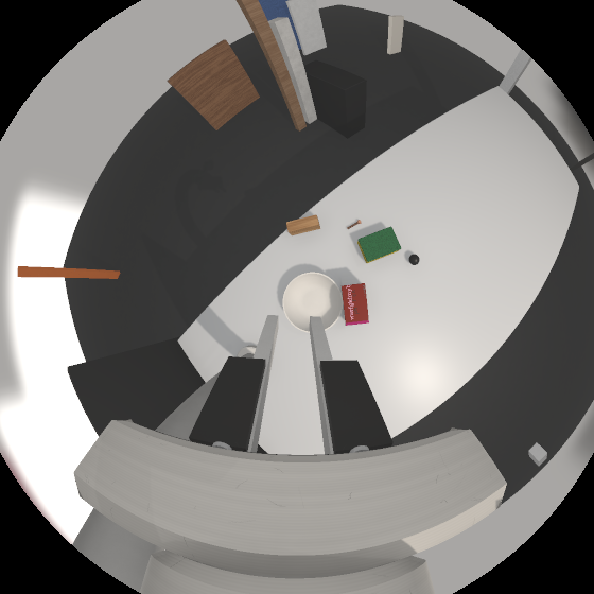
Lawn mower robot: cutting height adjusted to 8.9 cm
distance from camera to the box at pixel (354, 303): 41.1 cm.
